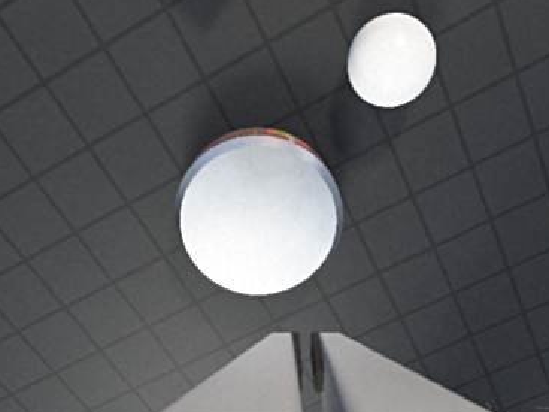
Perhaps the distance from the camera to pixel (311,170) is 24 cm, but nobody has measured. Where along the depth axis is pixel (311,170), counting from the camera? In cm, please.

22

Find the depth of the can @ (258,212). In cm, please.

22

